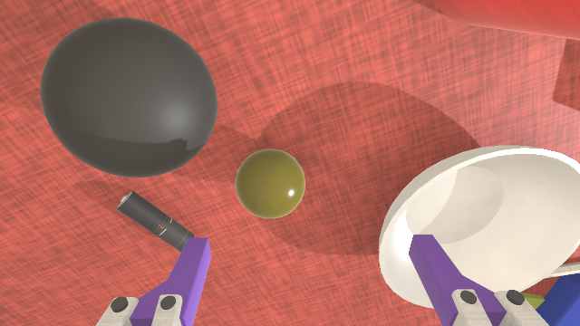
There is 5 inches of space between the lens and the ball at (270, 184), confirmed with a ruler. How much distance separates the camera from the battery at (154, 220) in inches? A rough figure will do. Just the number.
6
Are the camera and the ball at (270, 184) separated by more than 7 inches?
Nope.
